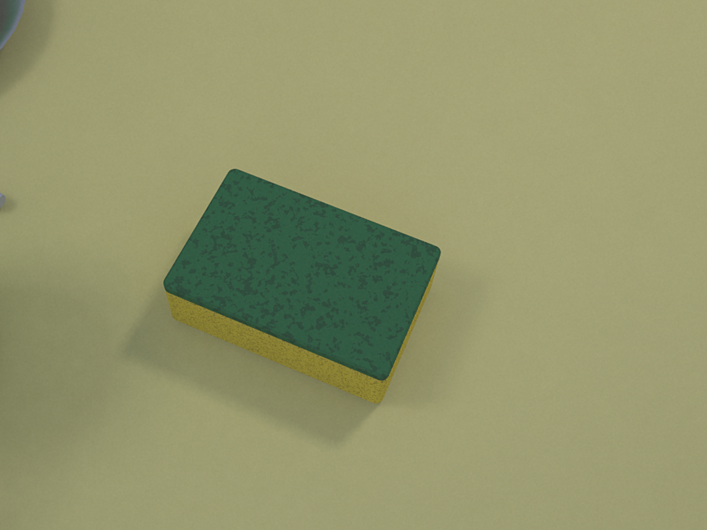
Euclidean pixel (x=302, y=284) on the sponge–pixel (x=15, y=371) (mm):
137
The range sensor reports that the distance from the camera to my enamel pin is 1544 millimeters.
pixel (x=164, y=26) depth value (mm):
509
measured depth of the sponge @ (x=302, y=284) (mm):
396
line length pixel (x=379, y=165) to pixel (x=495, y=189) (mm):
61
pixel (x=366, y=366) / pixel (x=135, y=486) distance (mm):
111
